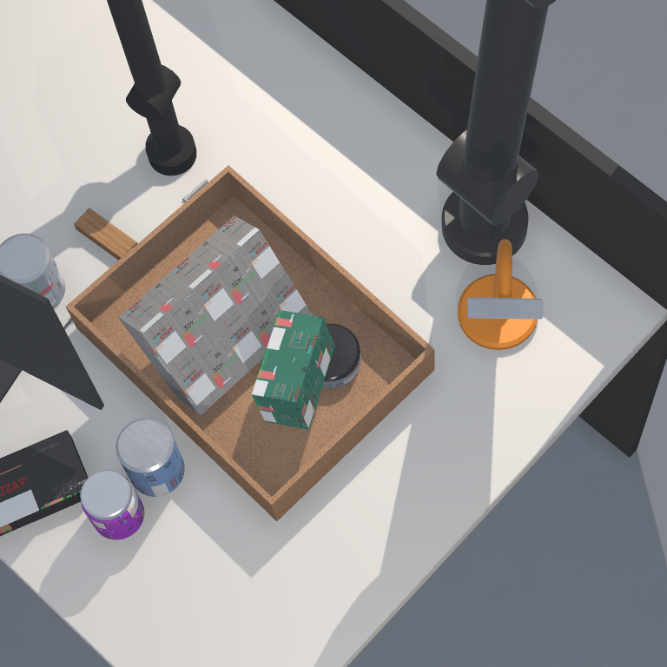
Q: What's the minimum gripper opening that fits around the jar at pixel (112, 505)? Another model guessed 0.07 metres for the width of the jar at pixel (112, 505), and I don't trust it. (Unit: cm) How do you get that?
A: Depth ≈ 213.3 cm
Edge pixels: (89, 519), (134, 489)
Size in pixels = √((134 - 89)² + (519 - 489)²) = 54 px
Focal length ≈ 1680 px
Actual size = depth × size in pixels / focal length = 213.3 × 54 / 1680 = 6.9 cm
